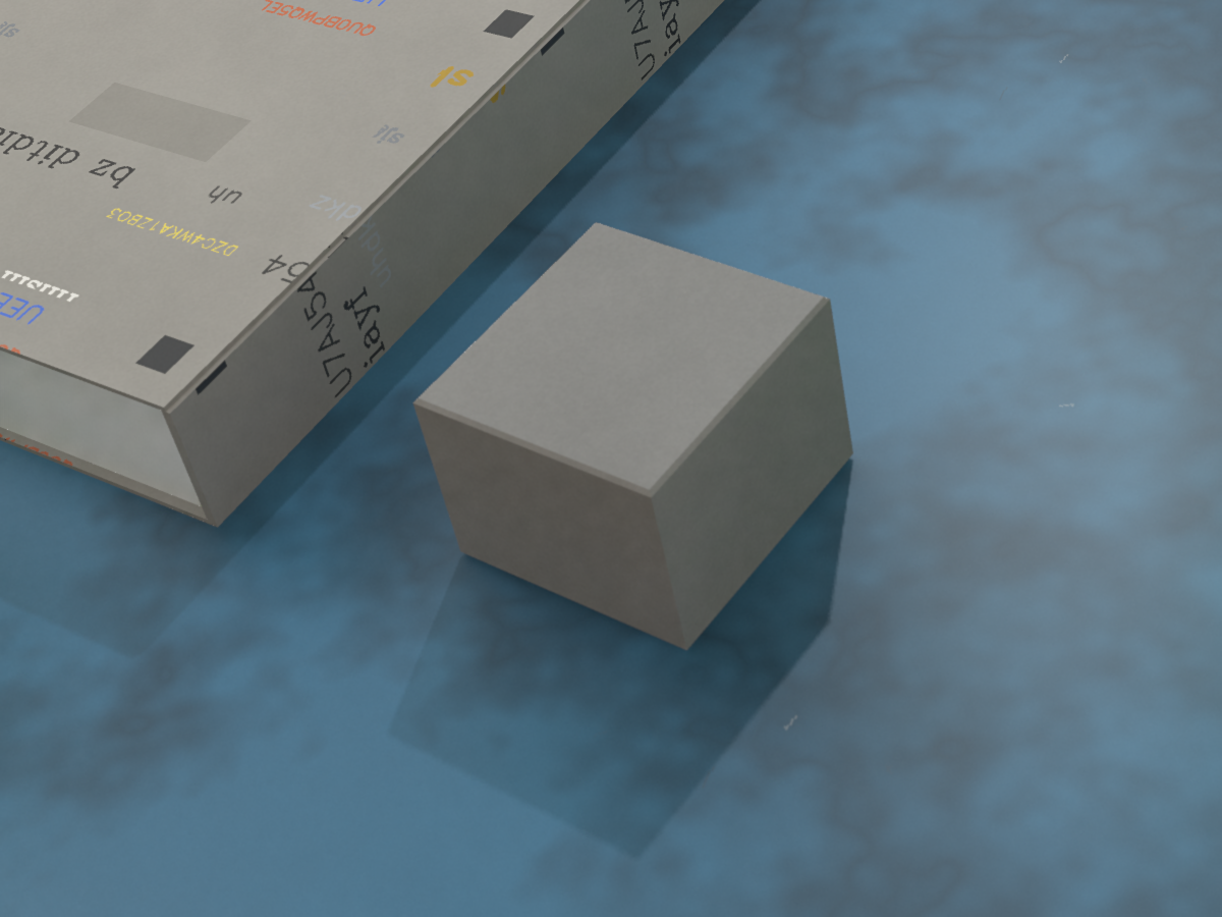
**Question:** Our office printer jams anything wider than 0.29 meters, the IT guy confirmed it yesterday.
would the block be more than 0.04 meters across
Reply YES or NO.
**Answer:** YES.

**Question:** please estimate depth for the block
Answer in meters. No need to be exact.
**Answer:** 0.35 meters.

